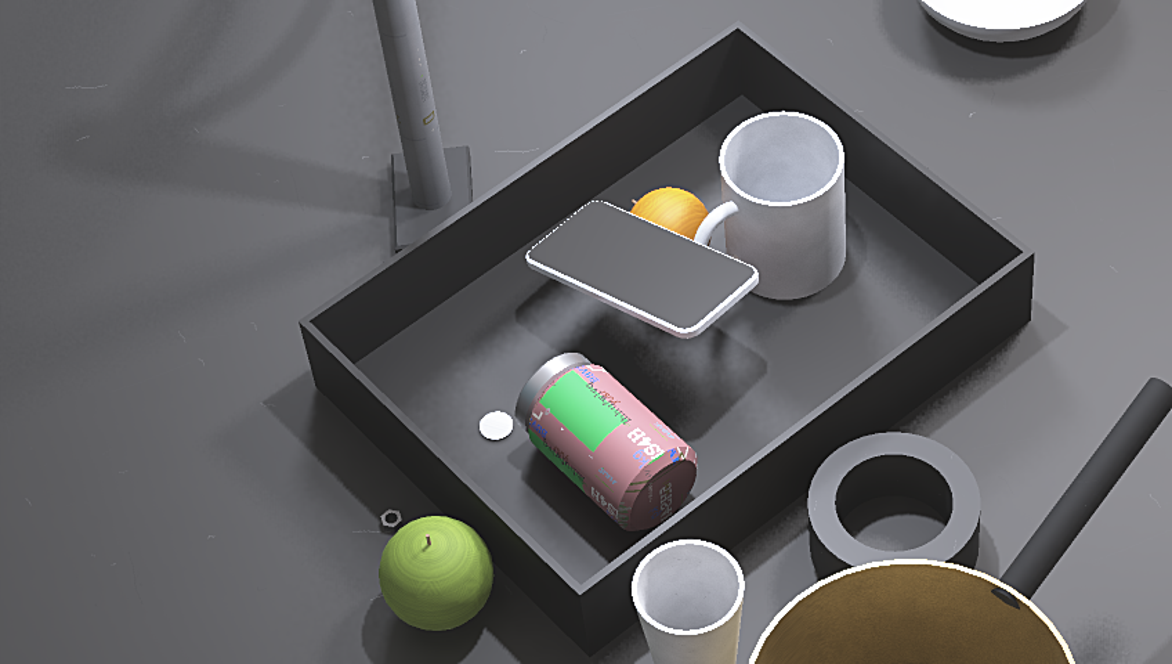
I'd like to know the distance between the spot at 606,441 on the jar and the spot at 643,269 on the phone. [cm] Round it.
about 14 cm
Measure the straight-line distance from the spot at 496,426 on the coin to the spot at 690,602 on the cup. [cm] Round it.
about 22 cm
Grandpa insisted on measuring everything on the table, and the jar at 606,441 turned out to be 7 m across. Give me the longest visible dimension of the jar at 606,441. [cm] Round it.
about 13 cm
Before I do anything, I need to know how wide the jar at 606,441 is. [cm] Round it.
I think there's been a mix-up: it looks like 7 cm, not 7 m.
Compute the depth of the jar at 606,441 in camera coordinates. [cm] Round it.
about 191 cm
